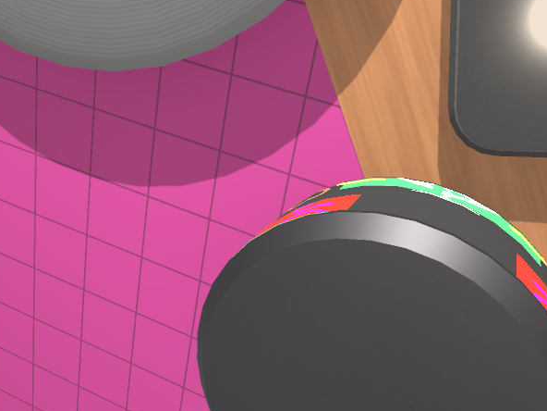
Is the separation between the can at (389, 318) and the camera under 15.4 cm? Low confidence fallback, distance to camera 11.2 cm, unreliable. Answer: yes
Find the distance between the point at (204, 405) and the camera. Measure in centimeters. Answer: about 18 cm
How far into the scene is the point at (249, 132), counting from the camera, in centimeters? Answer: about 14.2 cm
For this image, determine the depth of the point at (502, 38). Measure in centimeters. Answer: about 10.3 cm
